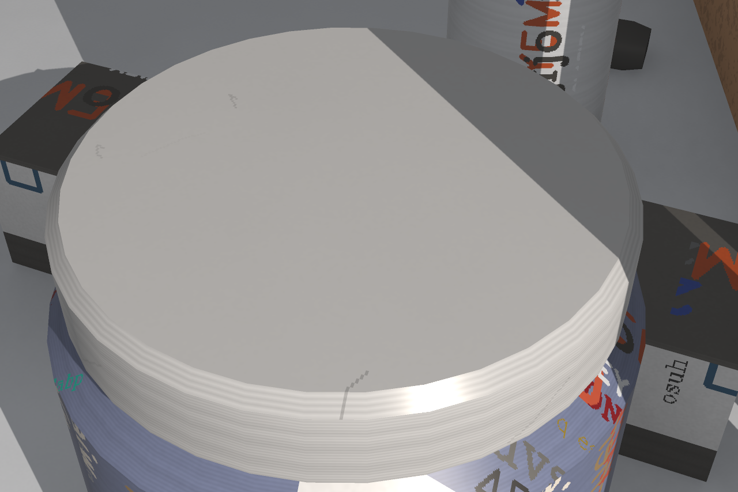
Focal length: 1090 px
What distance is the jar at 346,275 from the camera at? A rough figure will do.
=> Maybe 12 cm.
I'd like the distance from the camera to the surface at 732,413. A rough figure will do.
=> It's 25 cm away.
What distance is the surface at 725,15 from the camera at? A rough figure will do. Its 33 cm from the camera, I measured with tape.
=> Using the given value, 33 cm.
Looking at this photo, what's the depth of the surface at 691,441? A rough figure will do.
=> The camera is 22 cm from the surface at 691,441.
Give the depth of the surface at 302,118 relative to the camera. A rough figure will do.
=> It's 14 cm away.
